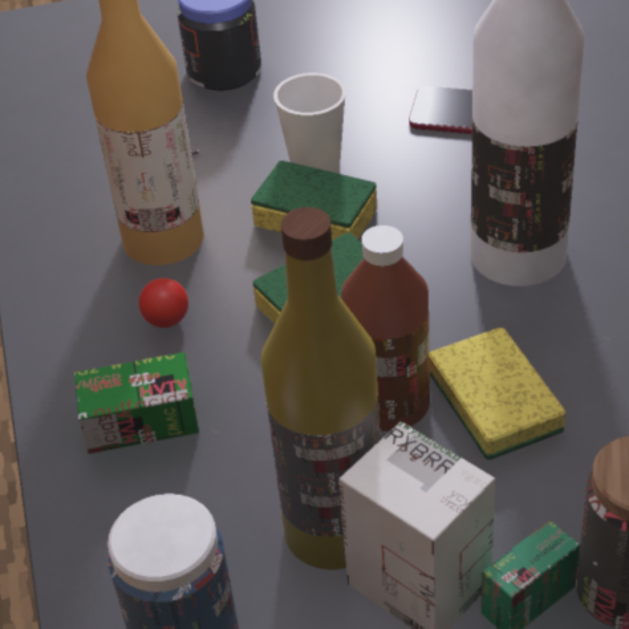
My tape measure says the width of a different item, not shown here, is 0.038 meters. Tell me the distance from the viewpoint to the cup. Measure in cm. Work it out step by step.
True size ≈ 6.0 cm
Opposite edges: (280, 119), (343, 124)
Size in pixels = √((343 - 280)² + (124 - 119)²) = 63 px
Focal length ≈ 1370 px
Distance = focal length × true size / size in pixels = 1370 × 6.0 / 63 = 130.5 cm
